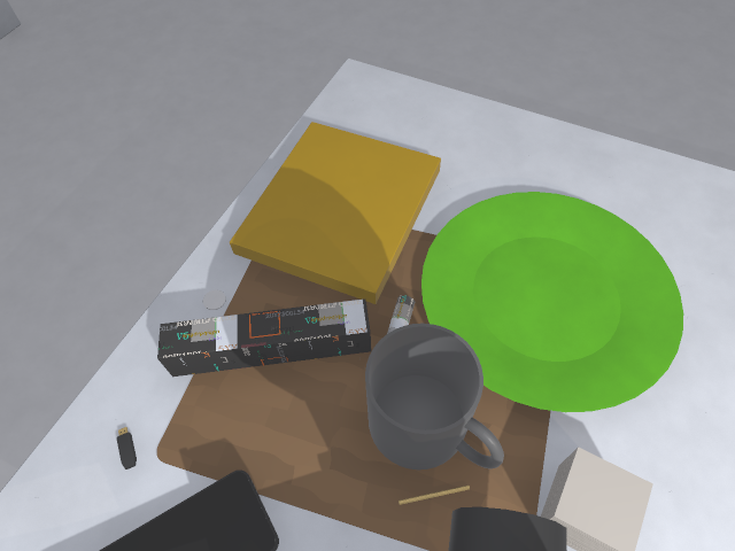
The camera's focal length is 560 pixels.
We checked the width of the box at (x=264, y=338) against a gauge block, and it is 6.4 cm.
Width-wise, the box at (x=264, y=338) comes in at 6.4 cm.
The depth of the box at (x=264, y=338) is 63.4 cm.
